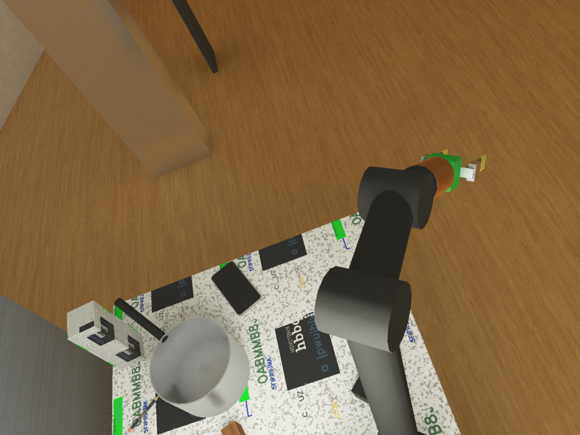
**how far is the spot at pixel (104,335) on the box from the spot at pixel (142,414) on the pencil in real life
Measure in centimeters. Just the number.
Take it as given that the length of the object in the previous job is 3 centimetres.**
21.3

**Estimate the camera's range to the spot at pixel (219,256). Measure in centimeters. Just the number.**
224.6

